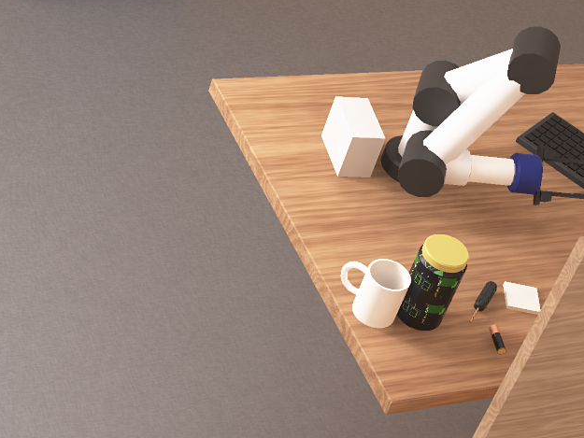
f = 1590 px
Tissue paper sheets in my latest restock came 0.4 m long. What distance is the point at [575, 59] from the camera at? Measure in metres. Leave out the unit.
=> 4.59
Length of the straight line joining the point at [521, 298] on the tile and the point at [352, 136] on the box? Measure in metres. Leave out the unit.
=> 0.38
